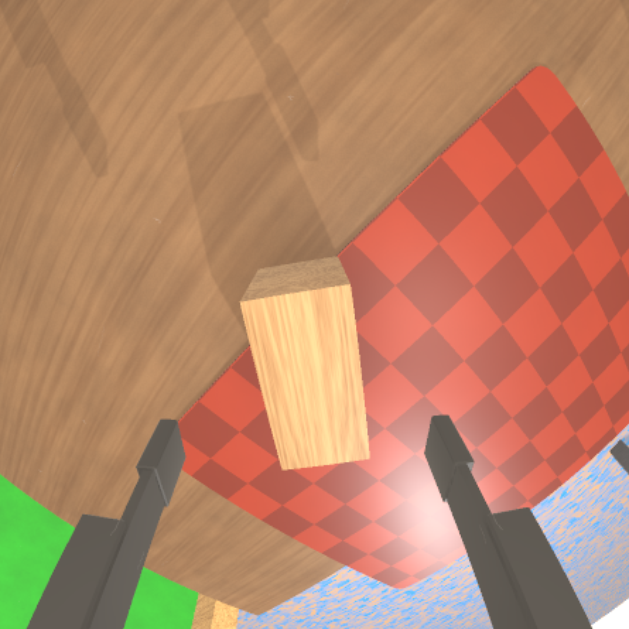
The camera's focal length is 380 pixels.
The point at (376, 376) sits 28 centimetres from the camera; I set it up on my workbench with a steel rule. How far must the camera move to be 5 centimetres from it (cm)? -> 23 centimetres.
